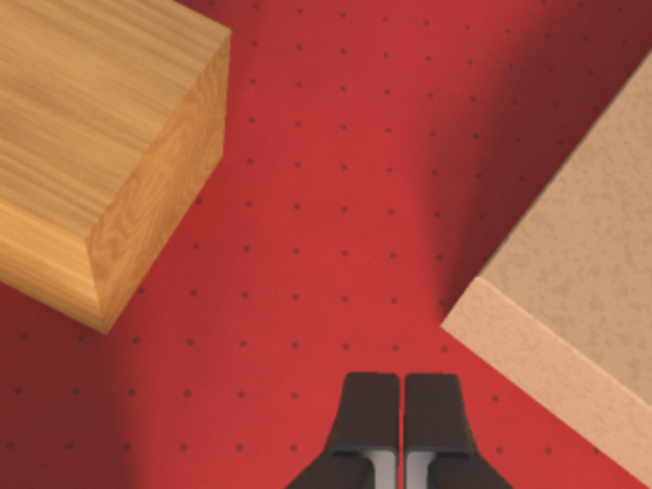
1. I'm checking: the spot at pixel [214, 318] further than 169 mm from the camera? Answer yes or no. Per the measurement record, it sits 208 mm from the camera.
Yes.
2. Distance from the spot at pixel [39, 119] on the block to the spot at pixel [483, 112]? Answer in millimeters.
113 mm.
